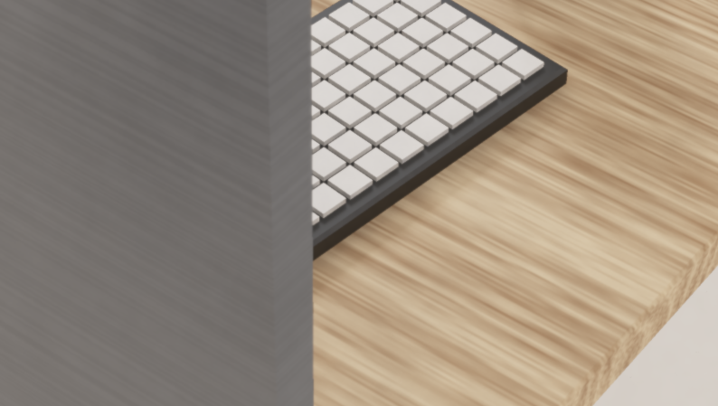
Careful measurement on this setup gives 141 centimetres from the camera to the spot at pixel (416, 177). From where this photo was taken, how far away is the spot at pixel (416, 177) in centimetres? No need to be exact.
141 centimetres

